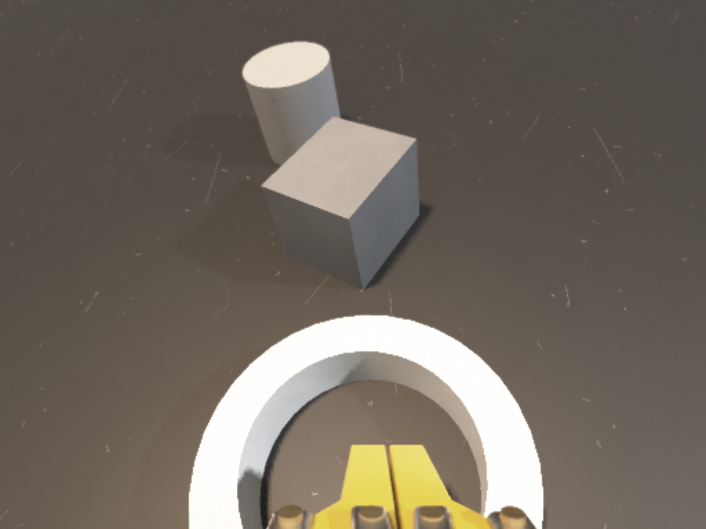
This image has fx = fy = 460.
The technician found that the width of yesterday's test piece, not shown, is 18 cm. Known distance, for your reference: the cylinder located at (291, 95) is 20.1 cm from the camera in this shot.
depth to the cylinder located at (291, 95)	20.1 cm
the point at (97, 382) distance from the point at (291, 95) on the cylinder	13.9 cm
